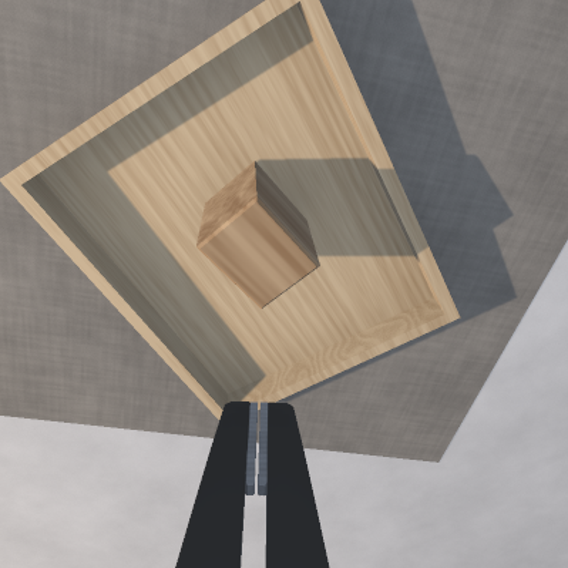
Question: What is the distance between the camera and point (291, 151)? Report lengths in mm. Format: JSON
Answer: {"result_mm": 227}

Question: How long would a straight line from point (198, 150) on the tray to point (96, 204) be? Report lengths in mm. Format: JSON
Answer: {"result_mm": 60}

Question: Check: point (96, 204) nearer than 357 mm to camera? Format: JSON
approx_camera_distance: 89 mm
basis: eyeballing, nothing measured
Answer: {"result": true}

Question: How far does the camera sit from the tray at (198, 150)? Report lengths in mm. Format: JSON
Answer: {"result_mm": 224}

